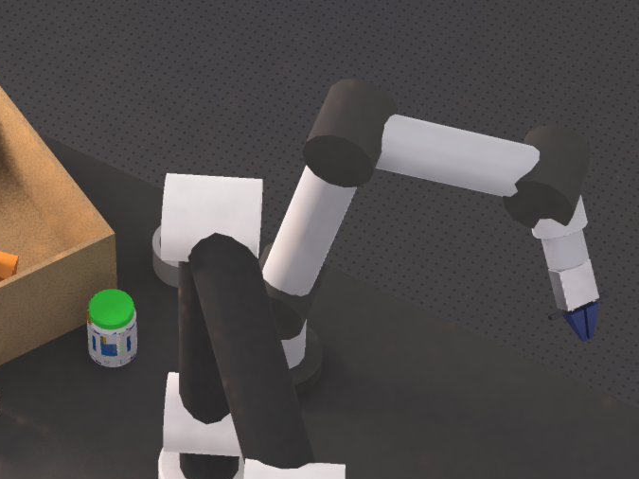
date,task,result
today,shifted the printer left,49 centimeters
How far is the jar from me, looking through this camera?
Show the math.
Actual size: about 11.4 cm
Edges: (112, 289), (112, 366)
Size in pixels = 366 - 289 = 77 px
Focal length: about 2470 px
Depth = focal length * actual size / size in pixels = 2470 * 11.4 / 77 = 365.7 cm
